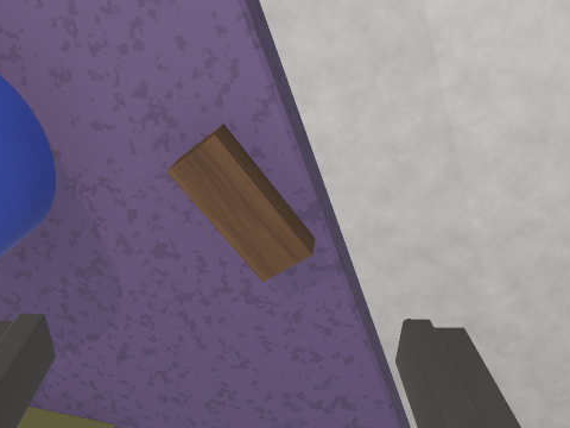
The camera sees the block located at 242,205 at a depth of 18.2 cm.
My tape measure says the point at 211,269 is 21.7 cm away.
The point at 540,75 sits 80.5 cm from the camera.
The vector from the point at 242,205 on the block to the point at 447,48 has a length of 74.3 cm.
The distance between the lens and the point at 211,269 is 21.7 cm.
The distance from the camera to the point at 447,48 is 80.2 cm.
